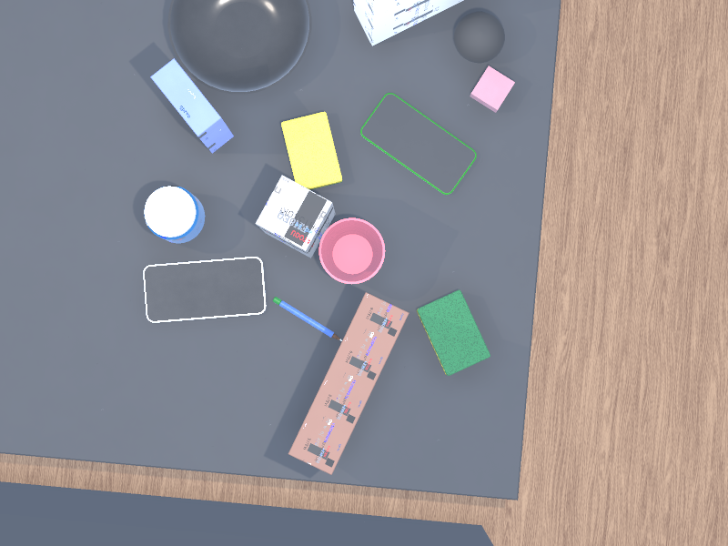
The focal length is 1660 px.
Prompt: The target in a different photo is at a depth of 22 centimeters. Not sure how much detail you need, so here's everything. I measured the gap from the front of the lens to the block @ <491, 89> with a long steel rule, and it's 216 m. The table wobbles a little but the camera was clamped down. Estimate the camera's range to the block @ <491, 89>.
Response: About 216 centimeters, going by the photo. Is 216 m a typo?

